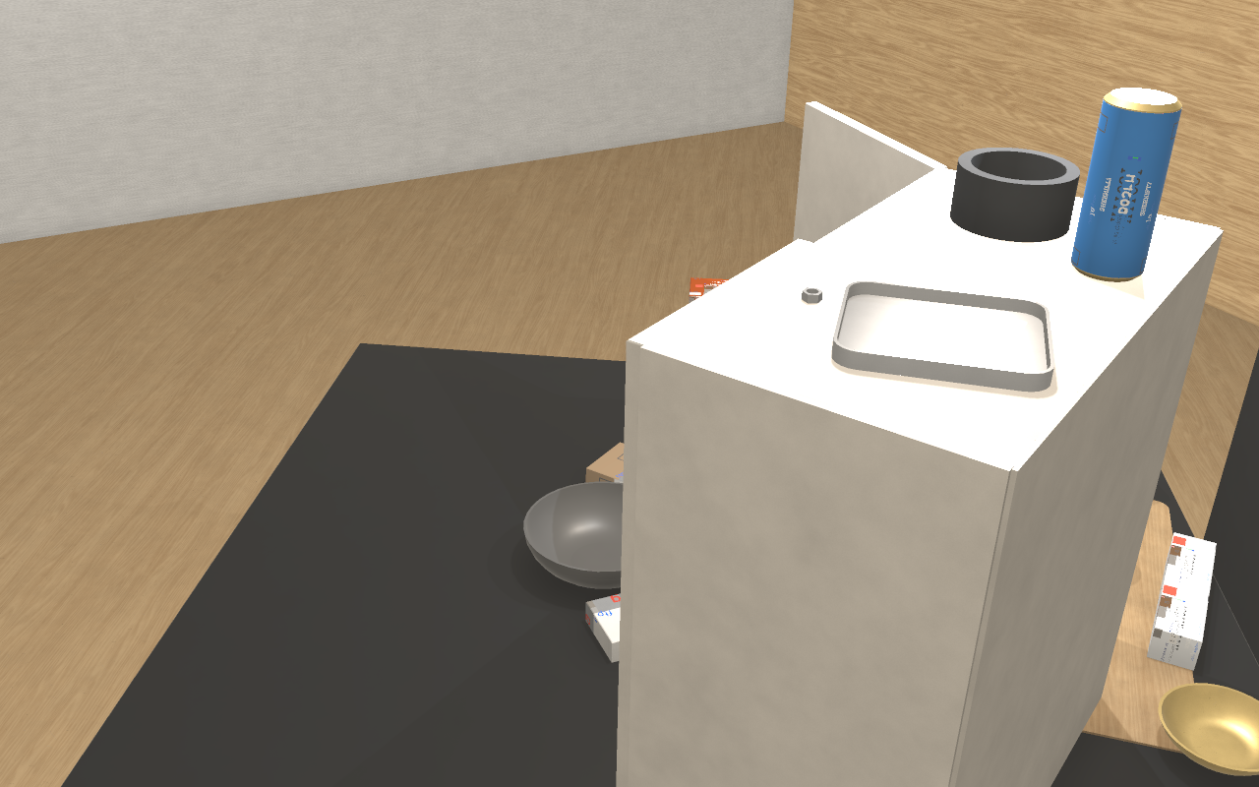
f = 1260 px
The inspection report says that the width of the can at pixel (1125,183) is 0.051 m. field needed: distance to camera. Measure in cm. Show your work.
Actual size ~ 5.1 cm, as given
Opposite edges: (1088, 177), (1161, 192)
Apparent size = sqrt((1161 - 1088)**2 + (192 - 177)**2) = 75 px
Distance from the camera = focal length * actual size / apparent size = 1260 * 5.1 / 75 = 85.7 cm
